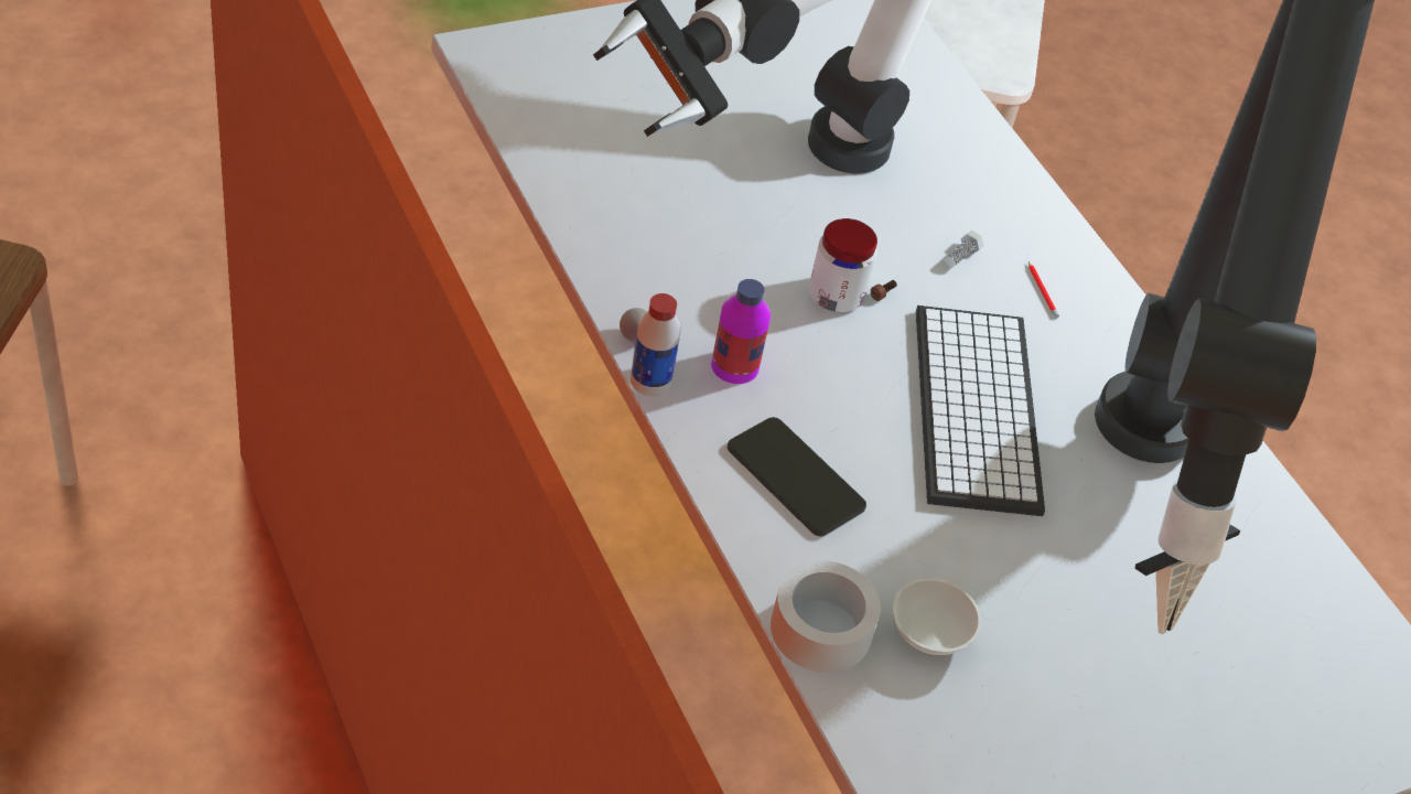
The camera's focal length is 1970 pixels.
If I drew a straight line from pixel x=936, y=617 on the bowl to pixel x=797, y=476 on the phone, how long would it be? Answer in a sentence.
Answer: The 3D distance between pixel x=936, y=617 on the bowl and pixel x=797, y=476 on the phone comes to 0.7 ft.
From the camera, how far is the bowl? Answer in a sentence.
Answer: The range from the camera to the bowl is 6.7 ft.
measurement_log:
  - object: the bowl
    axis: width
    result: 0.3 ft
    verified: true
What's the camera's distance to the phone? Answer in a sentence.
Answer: The camera sees the phone at a depth of 7.3 ft.
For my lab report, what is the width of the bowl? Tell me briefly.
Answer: Edge to edge, the bowl spans 0.3 ft.
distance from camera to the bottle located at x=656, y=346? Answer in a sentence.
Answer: The camera is separated from the bottle located at x=656, y=346 by 7.3 ft.
